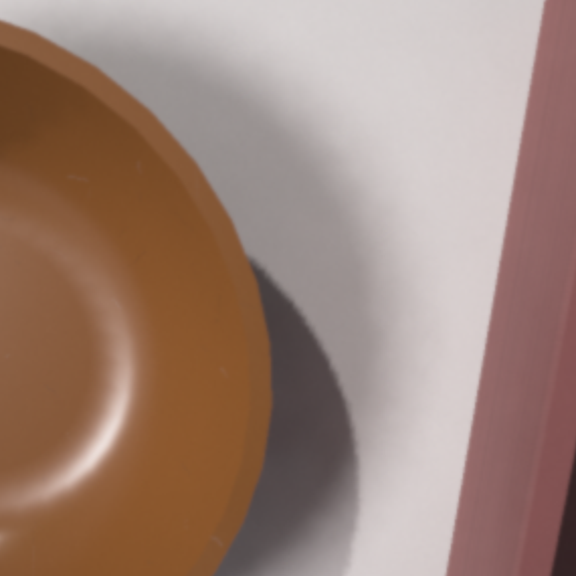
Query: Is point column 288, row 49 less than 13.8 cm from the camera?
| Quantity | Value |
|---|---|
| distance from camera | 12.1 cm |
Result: Yes.
